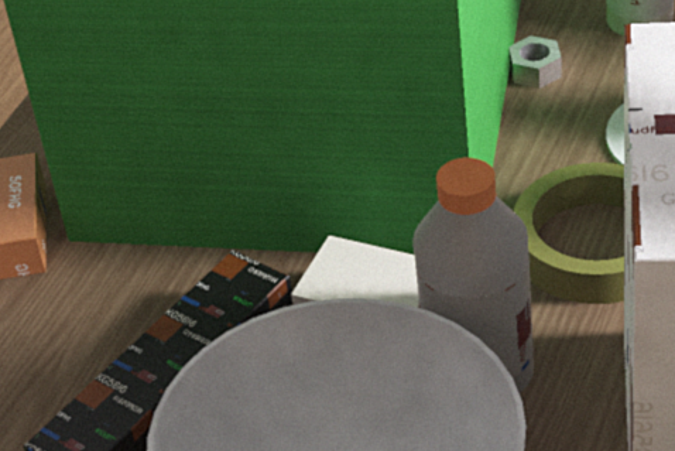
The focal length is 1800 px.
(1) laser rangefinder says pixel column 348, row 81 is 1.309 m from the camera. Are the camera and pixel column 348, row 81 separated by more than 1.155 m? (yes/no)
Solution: yes
